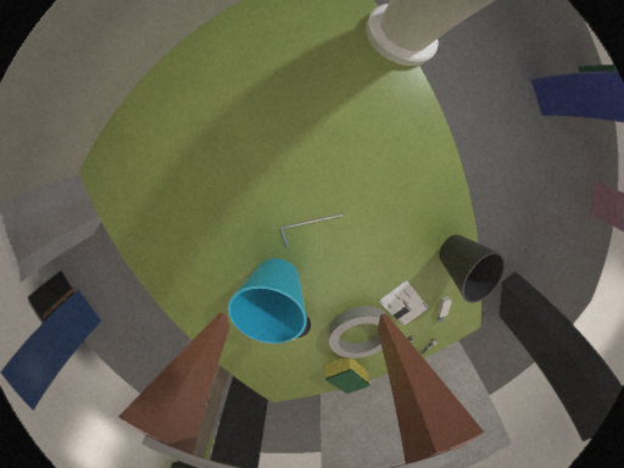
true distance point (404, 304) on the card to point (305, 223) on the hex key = 21 centimetres
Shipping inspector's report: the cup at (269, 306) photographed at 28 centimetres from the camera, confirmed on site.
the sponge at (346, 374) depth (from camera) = 33 centimetres
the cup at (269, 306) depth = 28 centimetres
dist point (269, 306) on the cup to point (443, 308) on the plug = 28 centimetres
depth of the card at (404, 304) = 31 centimetres
